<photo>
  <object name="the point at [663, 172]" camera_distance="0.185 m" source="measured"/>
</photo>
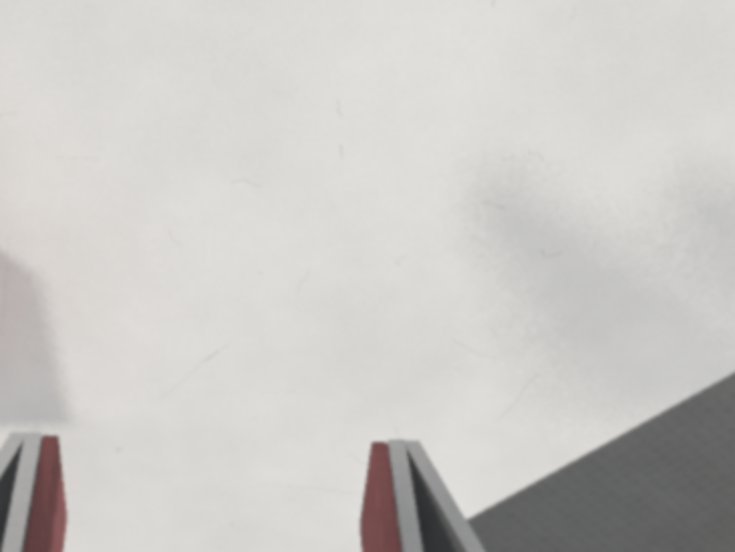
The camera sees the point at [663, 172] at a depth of 0.185 m.
